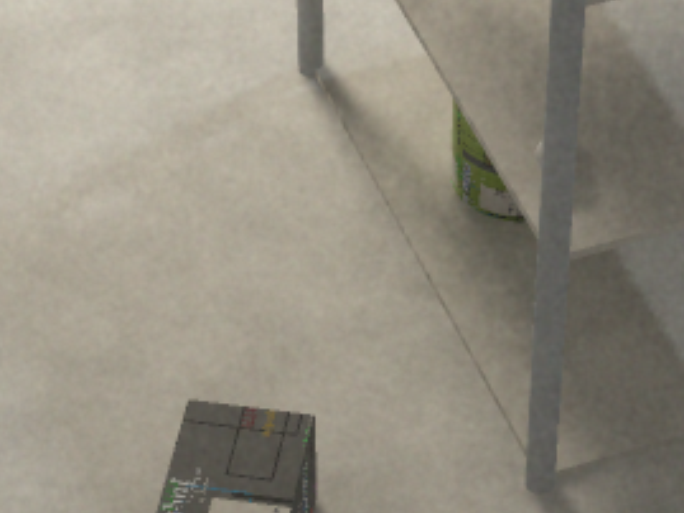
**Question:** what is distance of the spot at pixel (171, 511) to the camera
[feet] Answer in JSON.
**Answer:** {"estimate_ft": 5.5}

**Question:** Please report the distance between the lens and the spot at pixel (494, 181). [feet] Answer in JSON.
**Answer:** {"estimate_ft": 6.3}

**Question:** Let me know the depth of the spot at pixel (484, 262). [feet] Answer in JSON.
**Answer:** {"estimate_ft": 6.3}

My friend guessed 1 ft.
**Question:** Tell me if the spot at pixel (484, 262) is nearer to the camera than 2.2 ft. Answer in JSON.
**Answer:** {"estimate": false}

